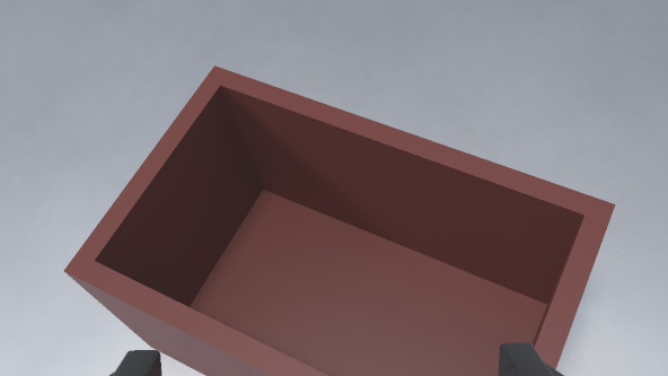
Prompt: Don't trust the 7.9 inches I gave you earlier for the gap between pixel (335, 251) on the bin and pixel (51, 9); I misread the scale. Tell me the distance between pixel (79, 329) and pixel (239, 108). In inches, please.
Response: I get 4.3 inches.

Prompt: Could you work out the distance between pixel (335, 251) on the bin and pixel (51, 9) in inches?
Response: It's about 8.3 inches.

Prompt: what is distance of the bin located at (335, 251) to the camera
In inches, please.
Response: About 10.3 inches.

